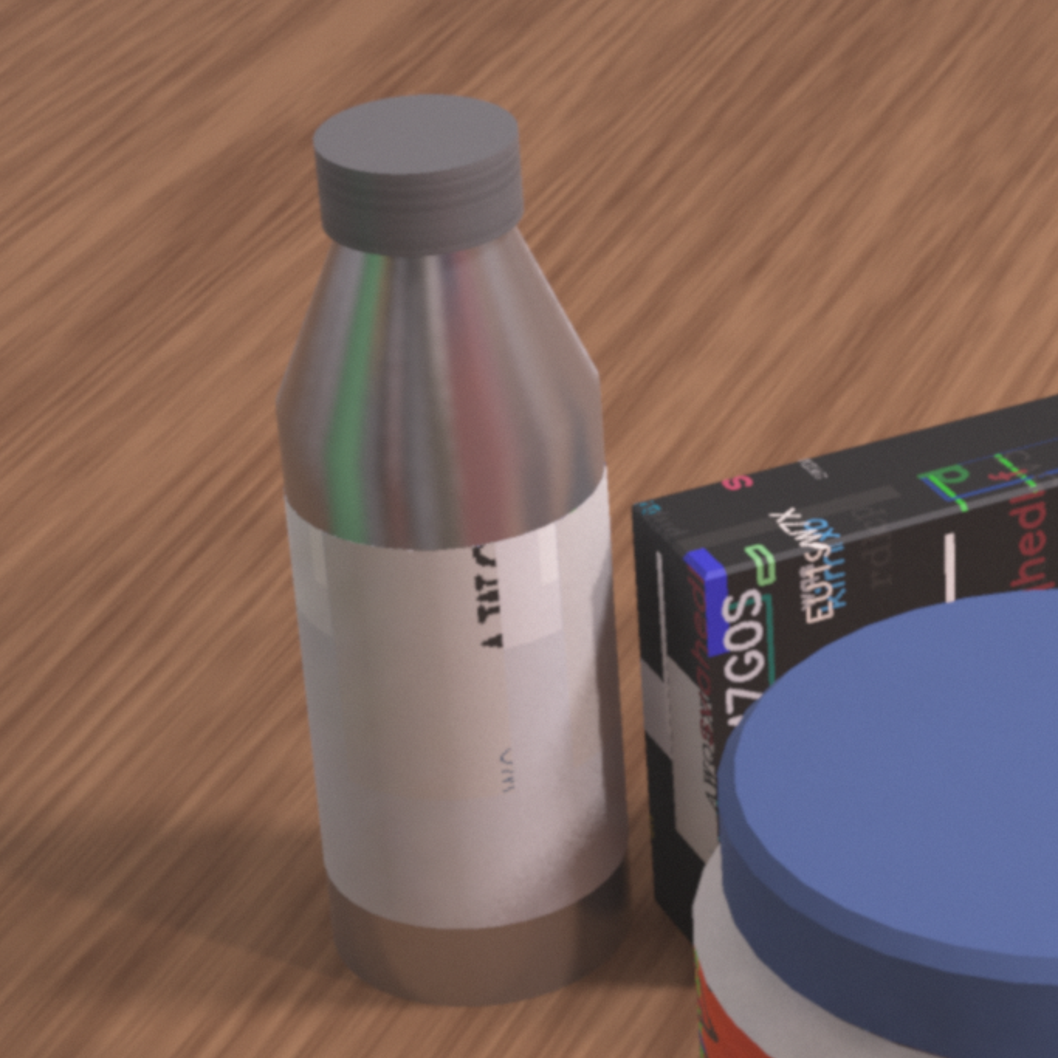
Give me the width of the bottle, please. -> 4.8 cm
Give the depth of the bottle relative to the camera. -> 56.1 cm
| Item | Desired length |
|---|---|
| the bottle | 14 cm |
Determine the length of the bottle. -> 14.5 cm
